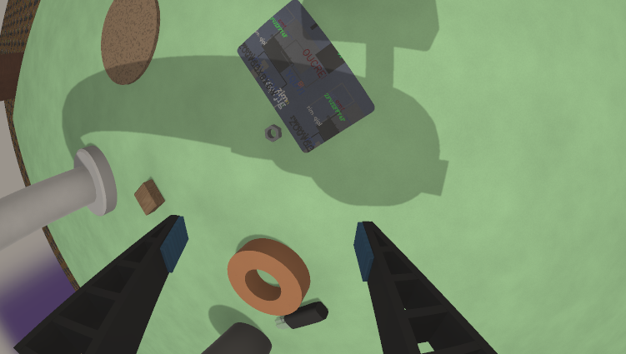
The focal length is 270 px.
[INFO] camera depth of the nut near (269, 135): 17cm
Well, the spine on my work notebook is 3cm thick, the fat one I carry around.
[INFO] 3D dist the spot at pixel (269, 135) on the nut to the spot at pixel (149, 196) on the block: 14cm
